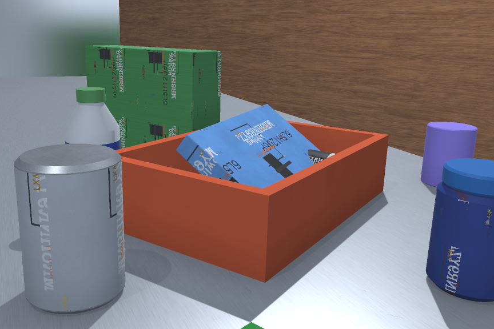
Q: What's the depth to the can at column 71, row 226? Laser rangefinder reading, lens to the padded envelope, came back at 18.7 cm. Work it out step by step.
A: Physical span: about 7.1 cm
Opposite edges: (19, 230), (123, 226)
Span in the image = sqrt((123 - 19)^2 + (230 - 226)^2) = 104 px
Focal length: about 490 px
Distance from the camera = focal length * physical span / span in the image = 490 * 7.1 / 104 = 33.5 cm
